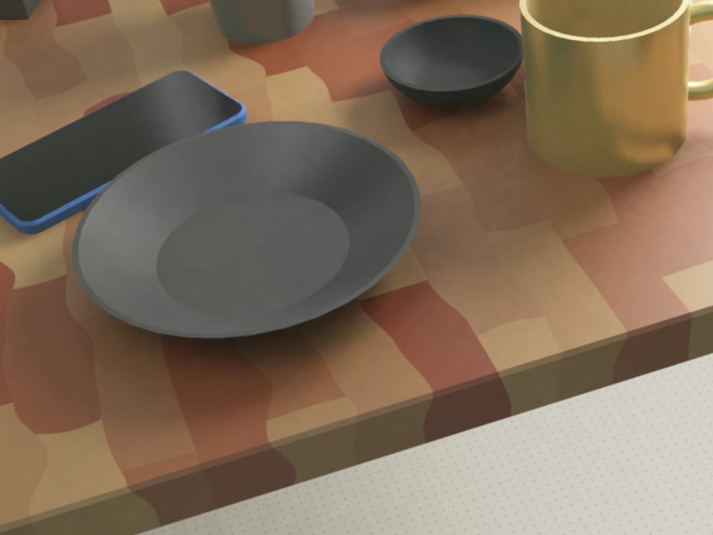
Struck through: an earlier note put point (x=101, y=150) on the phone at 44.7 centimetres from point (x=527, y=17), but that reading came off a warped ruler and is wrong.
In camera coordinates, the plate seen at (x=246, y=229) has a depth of 75.5 centimetres.
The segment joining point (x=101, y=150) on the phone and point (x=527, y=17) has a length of 25 centimetres.
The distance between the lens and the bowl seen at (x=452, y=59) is 85.5 centimetres.
